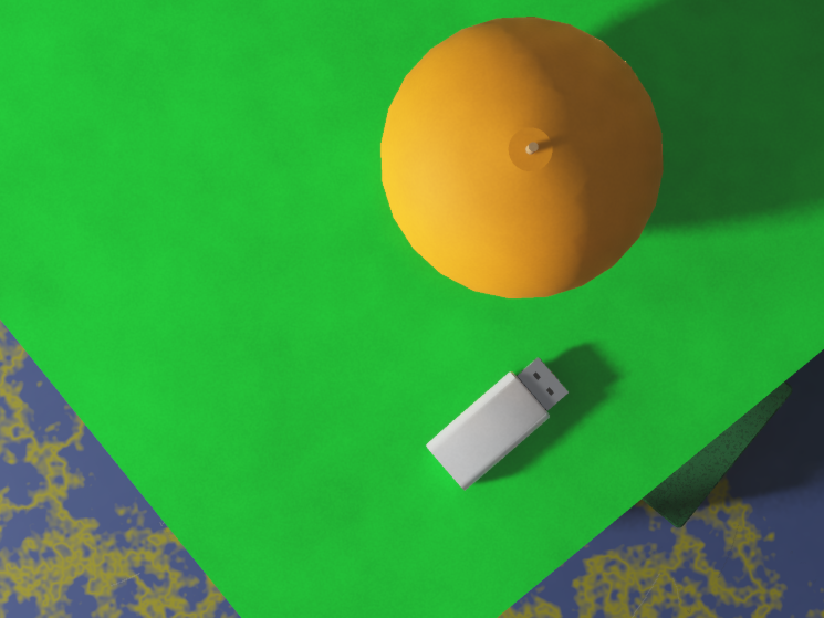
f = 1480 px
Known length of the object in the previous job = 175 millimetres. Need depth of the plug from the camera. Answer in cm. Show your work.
Physical size ≈ 4.3 cm
Edge pixels: (444, 468), (553, 374)
Apparent size = √((553 - 444)² + (468 - 374)²) = 144 px
Distance = focal length · physical size / apparent size = 1480 · 4.3 / 144 = 44.2 cm
